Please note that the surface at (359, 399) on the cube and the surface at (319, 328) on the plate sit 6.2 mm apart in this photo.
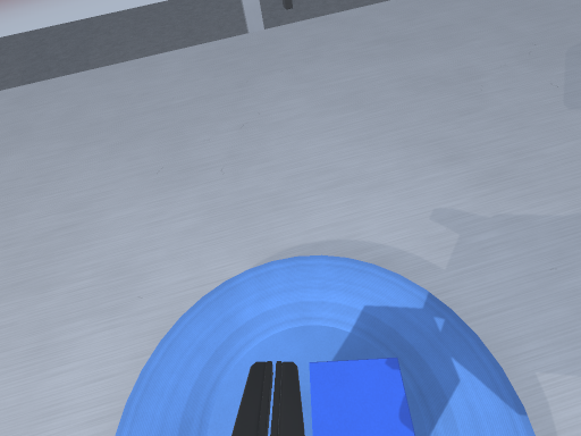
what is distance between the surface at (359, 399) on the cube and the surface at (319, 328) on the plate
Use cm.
6.2 mm can't be right. It looks like about 6.2 cm.

